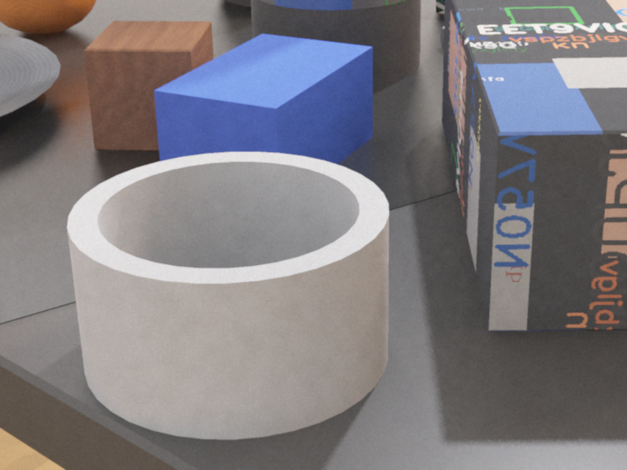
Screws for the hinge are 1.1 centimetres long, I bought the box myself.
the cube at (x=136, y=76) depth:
51.2 centimetres
